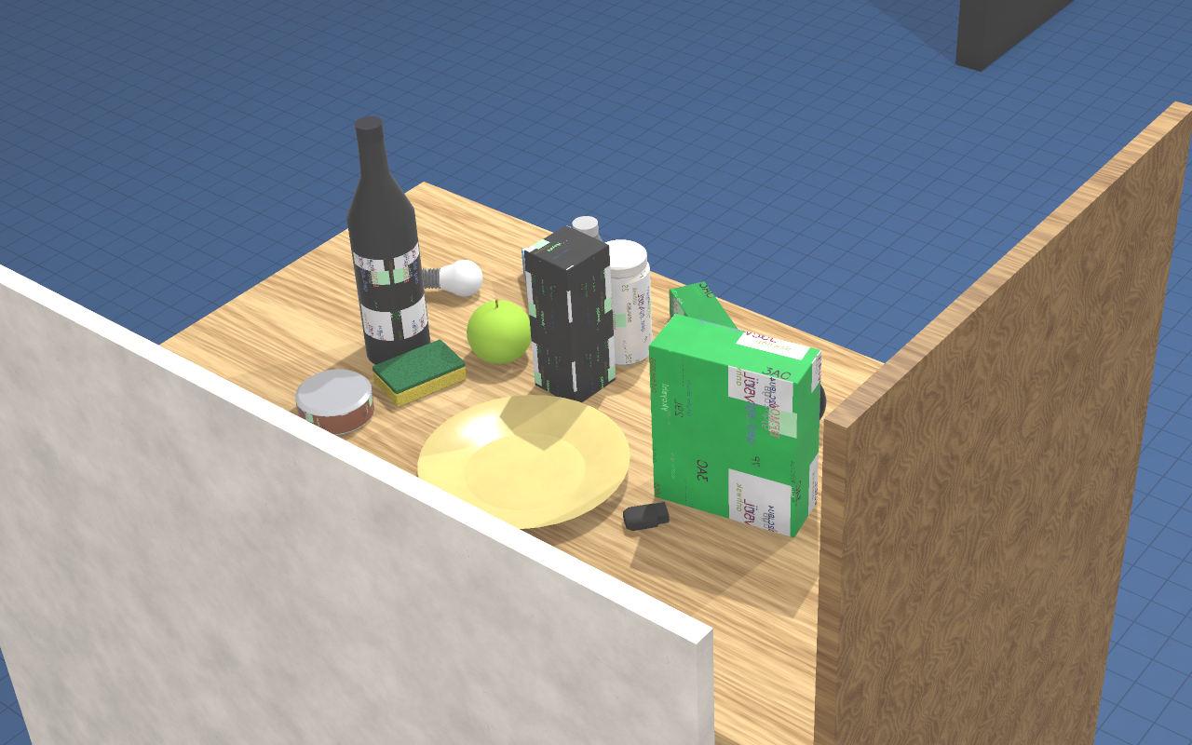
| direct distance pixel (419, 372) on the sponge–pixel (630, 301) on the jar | 25 centimetres |
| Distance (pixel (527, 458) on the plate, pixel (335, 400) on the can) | 23 centimetres |
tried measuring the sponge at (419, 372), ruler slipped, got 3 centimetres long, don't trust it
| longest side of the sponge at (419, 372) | 10 centimetres |
